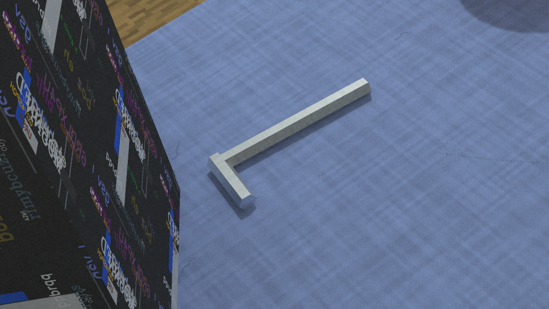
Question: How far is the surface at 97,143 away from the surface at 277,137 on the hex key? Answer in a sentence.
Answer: The direct distance between the surface at 277,137 on the hex key and the surface at 97,143 works out to 4.3 inches.

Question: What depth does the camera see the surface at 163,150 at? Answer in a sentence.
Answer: Along the camera's viewing axis, the surface at 163,150 is 13.4 inches out.

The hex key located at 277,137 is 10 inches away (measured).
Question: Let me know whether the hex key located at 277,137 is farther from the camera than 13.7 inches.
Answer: Nope.

